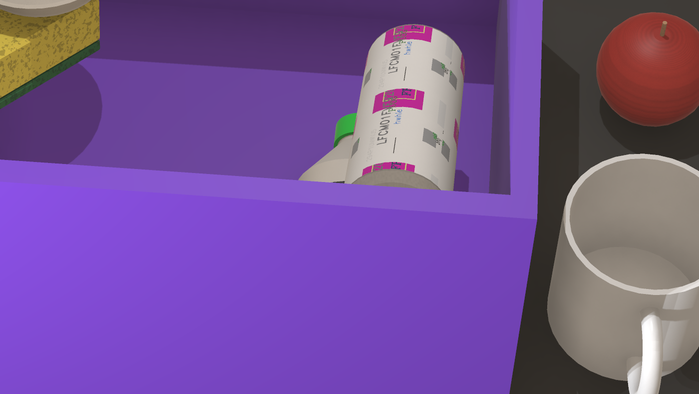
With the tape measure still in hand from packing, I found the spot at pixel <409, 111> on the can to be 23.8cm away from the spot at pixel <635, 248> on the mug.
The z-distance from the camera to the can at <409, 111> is 114.4cm.
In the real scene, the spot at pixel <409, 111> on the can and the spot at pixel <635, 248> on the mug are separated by 23.8cm, point to point.
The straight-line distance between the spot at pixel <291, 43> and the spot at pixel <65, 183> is 48.2cm.
